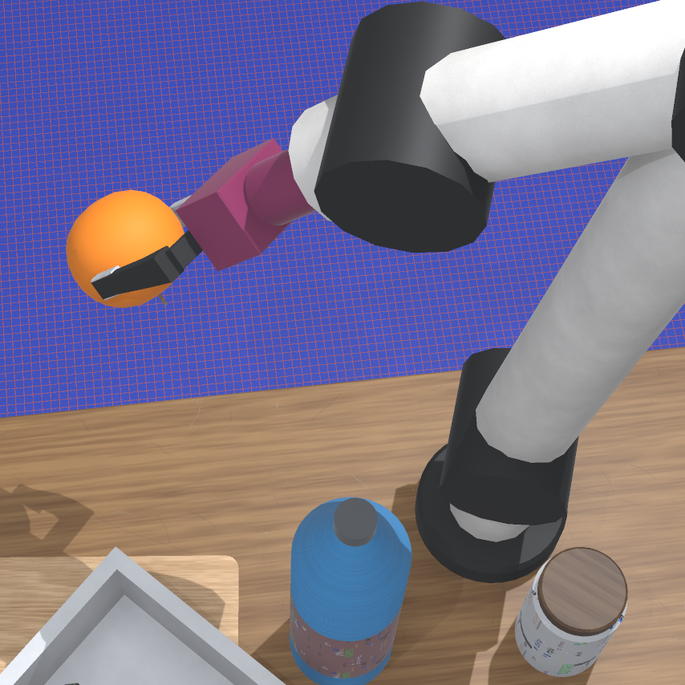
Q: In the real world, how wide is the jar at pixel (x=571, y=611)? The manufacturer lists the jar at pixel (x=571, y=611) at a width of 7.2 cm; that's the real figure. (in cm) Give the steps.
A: Physical size = 7.2 cm, as given
Answer: 7.2 cm
